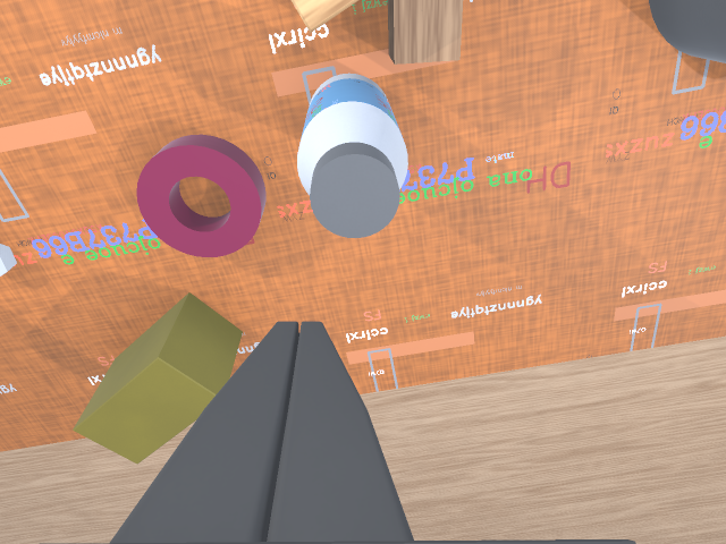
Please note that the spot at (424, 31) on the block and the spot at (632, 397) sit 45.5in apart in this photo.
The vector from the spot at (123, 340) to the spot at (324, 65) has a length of 7.1in.
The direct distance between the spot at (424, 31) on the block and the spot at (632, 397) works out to 45.5in.
